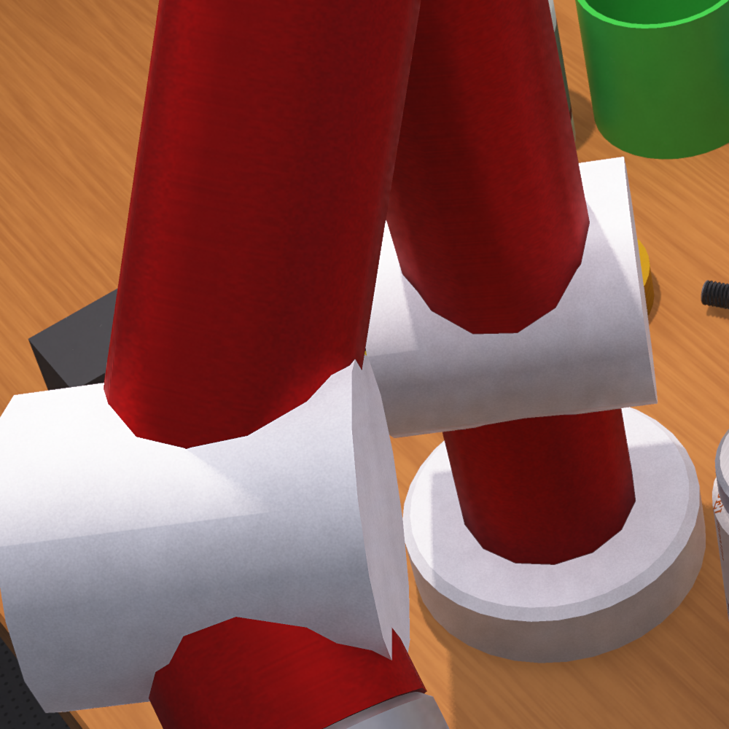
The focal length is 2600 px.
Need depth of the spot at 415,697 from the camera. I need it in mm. The camera is 736 millimeters from the spot at 415,697.
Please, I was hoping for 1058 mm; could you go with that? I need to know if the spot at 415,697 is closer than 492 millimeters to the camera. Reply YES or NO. NO
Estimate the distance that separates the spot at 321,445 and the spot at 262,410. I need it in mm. They're about 20 millimeters apart.
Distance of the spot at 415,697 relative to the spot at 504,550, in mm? That's roughly 332 millimeters.
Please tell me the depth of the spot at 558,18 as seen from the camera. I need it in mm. Looks like 1372 millimeters.
